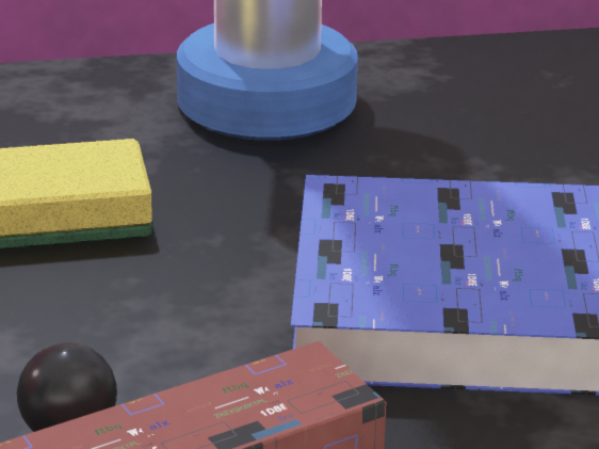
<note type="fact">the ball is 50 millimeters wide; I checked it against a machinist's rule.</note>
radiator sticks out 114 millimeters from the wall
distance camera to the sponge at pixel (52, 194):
1105 millimeters
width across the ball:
50 millimeters
